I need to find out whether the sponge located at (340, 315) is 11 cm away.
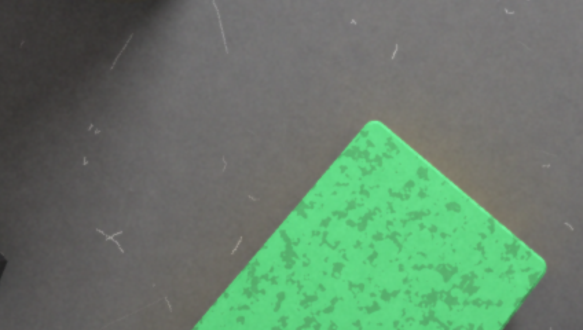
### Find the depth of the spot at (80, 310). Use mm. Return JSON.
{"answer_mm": 285}

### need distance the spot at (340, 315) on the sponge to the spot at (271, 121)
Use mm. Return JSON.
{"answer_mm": 68}

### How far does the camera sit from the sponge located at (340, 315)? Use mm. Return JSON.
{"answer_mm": 261}

